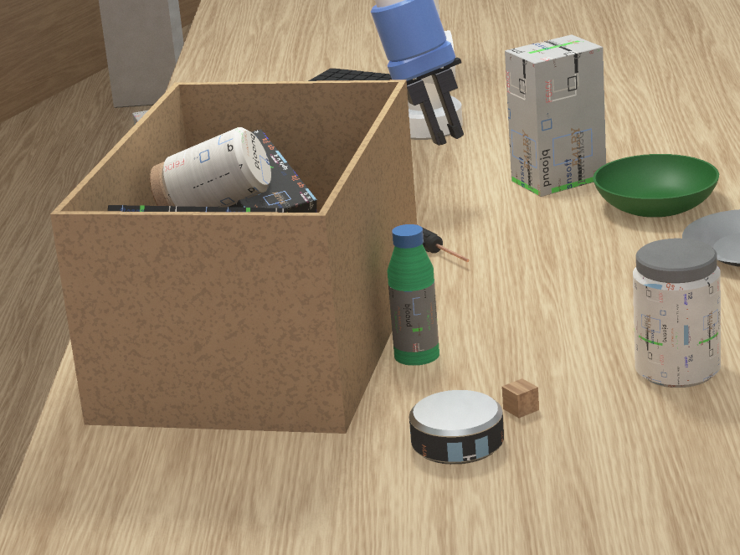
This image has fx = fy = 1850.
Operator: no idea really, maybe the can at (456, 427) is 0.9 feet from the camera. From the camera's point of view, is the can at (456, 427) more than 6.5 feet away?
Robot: Nope.
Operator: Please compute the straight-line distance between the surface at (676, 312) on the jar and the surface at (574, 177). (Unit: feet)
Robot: I get 1.8 feet.
